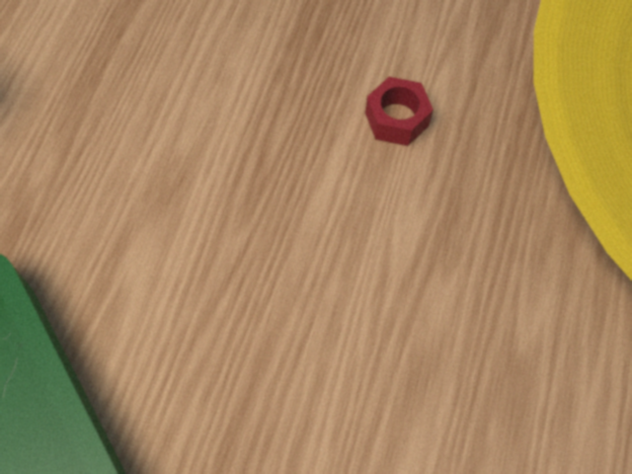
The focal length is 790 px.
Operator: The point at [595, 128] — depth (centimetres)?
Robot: Approx. 25 cm.
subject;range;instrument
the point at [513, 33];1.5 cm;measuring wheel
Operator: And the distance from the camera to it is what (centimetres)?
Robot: That 1.5 cm doesn't fit this picture. I'd estimate 28.5 cm.
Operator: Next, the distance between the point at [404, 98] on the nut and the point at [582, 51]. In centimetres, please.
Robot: Approx. 6.1 cm.
